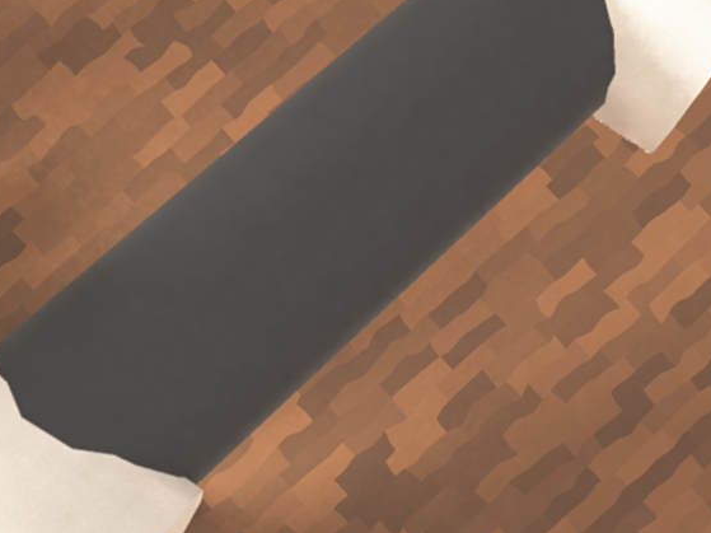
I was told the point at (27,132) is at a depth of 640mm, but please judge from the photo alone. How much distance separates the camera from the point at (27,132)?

approx. 889mm

